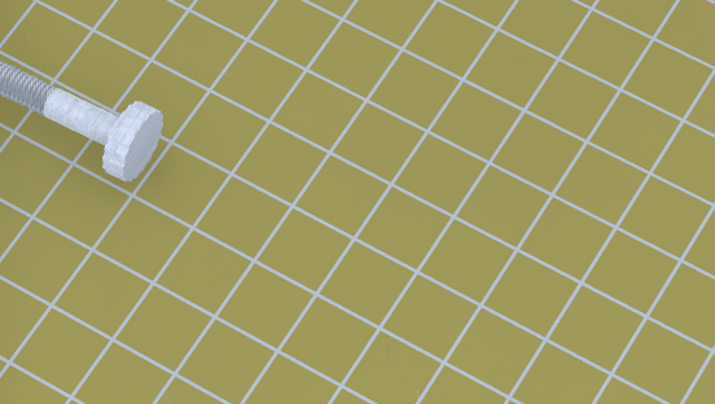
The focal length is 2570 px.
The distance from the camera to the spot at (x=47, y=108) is 62.6 cm.
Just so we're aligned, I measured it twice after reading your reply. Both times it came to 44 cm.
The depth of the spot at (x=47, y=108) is 44 cm.
